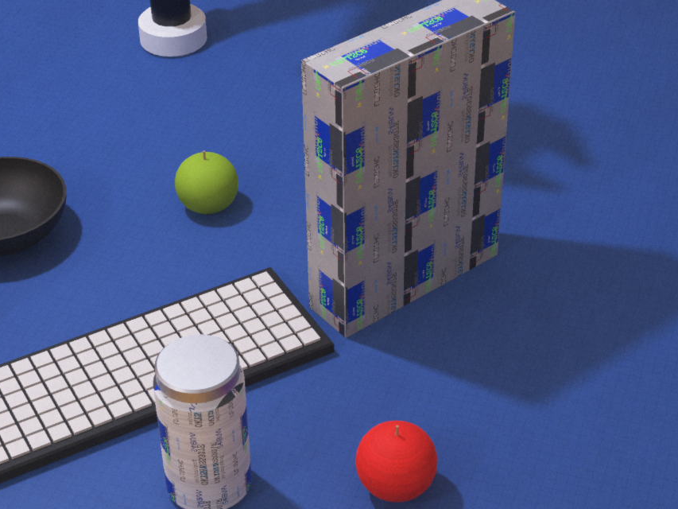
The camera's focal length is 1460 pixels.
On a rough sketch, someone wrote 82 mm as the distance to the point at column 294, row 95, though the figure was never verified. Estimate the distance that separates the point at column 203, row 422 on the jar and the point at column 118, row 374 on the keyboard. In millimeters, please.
205
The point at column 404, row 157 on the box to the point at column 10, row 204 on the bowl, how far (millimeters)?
472
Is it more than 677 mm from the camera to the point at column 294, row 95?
Yep.
